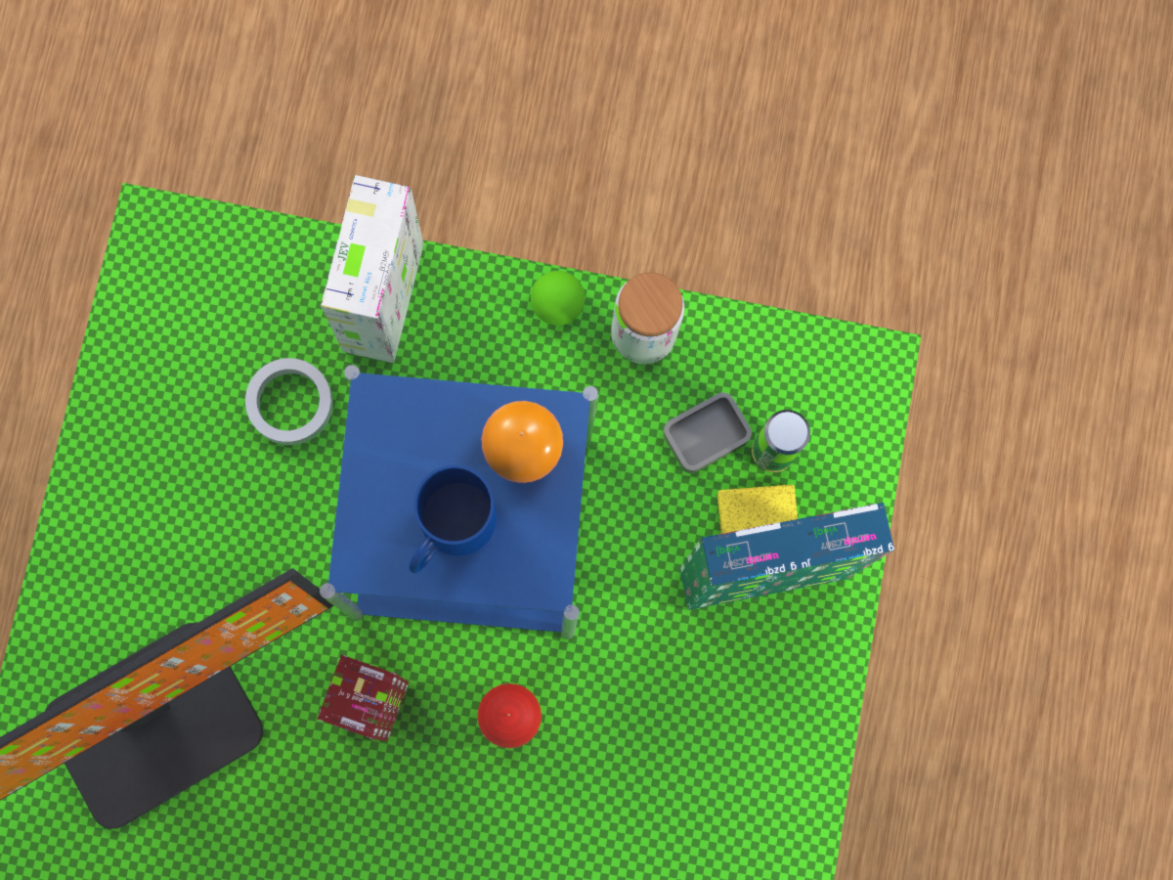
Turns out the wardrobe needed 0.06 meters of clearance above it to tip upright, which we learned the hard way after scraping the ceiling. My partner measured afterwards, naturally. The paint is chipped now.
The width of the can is 0.05 meters.
